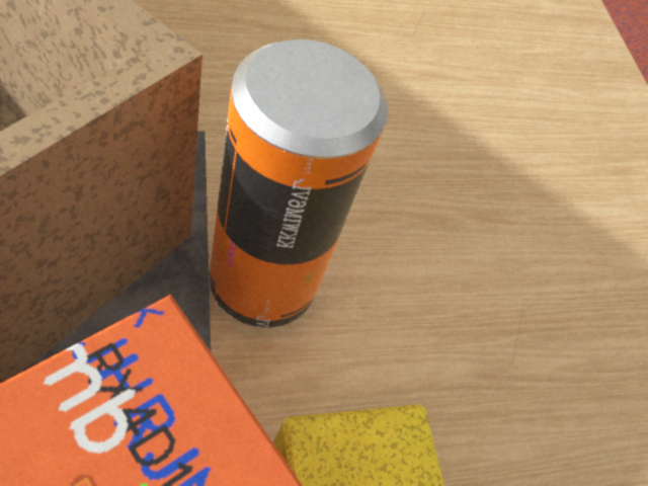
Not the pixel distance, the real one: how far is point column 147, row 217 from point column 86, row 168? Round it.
6 centimetres
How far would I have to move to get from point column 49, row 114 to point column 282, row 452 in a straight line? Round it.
15 centimetres
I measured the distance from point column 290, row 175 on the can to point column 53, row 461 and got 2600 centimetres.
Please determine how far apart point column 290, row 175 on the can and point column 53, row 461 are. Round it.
That 2600 centimetres doesn't fit this picture. I'd estimate 13 centimetres.
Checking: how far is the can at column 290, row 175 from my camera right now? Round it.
21 centimetres
